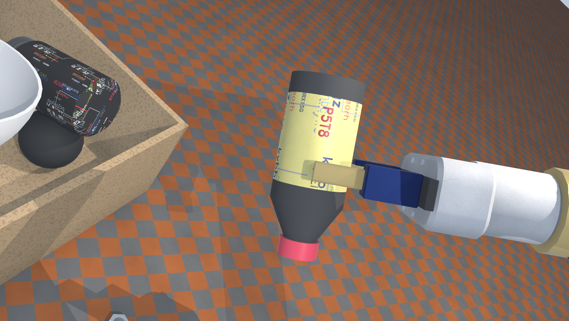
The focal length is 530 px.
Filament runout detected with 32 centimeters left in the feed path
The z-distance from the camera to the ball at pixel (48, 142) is 55.6 centimeters.
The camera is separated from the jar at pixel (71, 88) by 51.2 centimeters.
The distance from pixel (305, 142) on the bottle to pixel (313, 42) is 88.9 centimeters.
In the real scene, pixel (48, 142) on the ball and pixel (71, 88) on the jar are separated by 7.8 centimeters, point to point.
